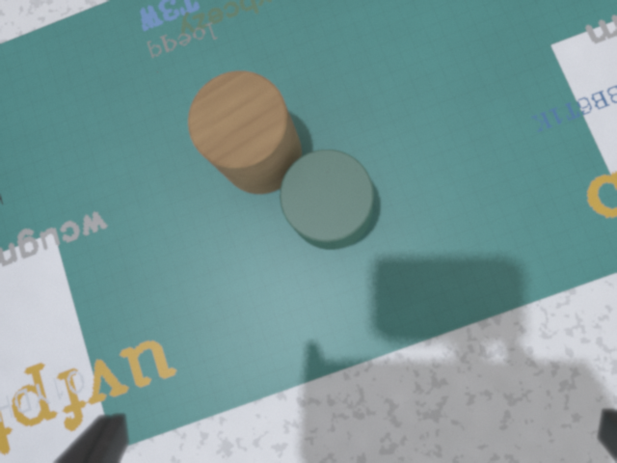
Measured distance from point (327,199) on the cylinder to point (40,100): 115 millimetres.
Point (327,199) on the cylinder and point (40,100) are 115 millimetres apart.
